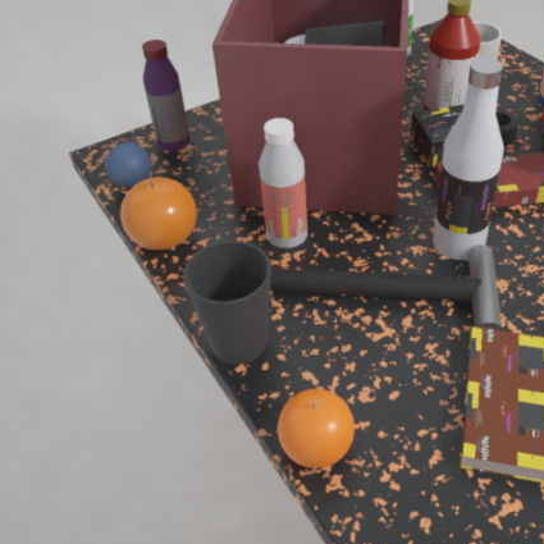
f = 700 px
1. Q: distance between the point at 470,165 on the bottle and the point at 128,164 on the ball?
0.419 m
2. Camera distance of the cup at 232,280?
0.693 m
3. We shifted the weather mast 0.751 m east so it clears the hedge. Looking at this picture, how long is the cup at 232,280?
0.119 m
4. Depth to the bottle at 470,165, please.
0.699 m
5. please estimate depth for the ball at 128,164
0.856 m
